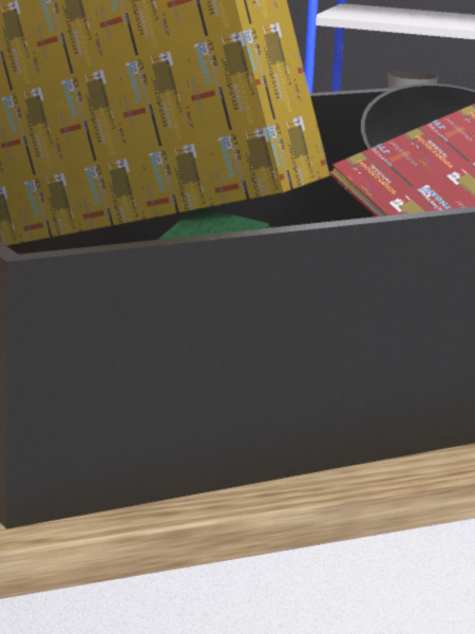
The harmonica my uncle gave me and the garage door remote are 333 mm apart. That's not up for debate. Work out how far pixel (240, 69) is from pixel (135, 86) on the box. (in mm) 97 mm
